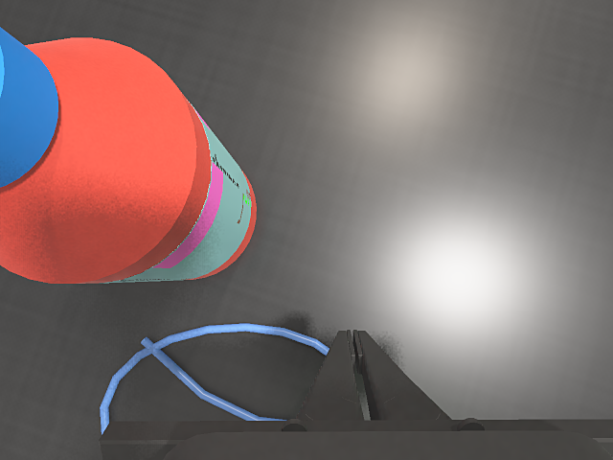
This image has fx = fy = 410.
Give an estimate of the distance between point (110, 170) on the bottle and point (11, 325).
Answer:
About 158 millimeters.
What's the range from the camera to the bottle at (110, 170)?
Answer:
Somewhere near 87 millimeters.
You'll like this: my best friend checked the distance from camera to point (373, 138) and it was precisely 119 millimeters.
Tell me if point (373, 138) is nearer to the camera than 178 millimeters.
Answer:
yes
